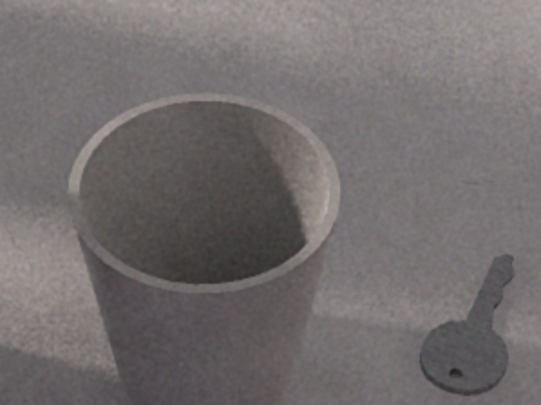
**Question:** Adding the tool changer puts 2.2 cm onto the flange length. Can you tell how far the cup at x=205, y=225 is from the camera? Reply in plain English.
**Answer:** The depth of the cup at x=205, y=225 is 68.1 cm.

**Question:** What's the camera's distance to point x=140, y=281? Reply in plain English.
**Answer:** The range from the camera to point x=140, y=281 is 60.8 cm.

